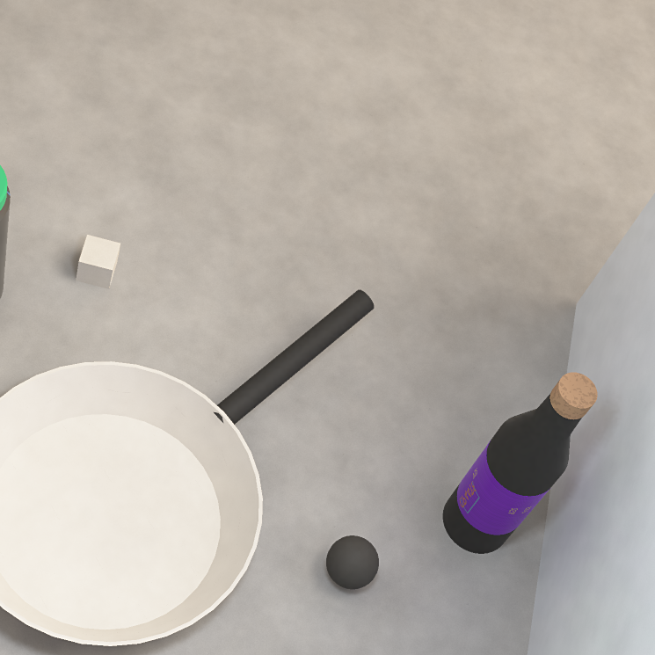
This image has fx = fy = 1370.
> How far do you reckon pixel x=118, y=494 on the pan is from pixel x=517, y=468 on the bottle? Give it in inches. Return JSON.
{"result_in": 12.7}
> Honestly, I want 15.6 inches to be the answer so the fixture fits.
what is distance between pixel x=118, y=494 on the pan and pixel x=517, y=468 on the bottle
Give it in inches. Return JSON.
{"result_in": 12.7}
